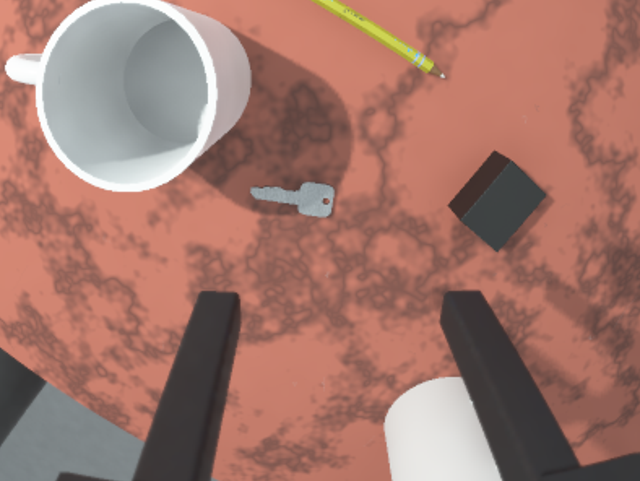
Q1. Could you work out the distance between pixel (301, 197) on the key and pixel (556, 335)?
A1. about 19.9 cm

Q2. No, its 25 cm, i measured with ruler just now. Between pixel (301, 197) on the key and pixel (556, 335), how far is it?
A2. 25 cm

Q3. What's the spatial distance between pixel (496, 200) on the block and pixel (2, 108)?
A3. about 36.3 cm

